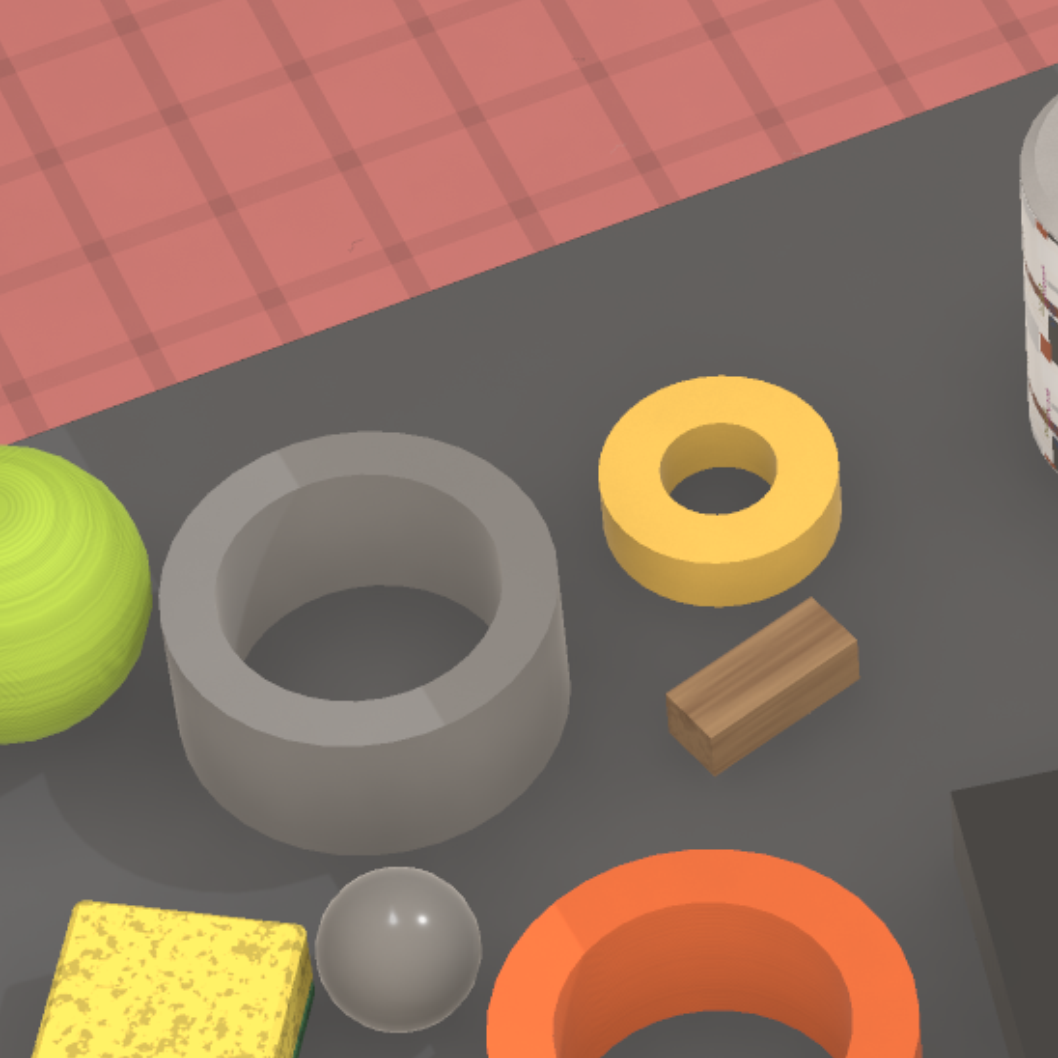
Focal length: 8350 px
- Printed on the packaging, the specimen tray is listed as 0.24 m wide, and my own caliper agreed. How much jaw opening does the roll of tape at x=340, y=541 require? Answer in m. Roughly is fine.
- Somewhere near 0.1 m.
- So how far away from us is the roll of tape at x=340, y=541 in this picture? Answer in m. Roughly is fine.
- 2.2 m or so.
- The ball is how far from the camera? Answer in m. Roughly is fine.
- The camera is 2.1 m from the ball.
